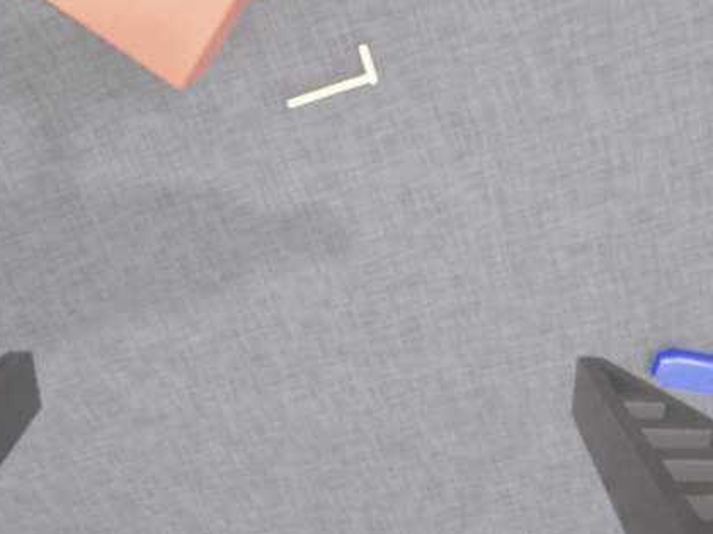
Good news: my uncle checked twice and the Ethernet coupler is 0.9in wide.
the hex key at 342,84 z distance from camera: 10.3in
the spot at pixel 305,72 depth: 10.4in
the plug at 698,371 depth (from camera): 11.9in
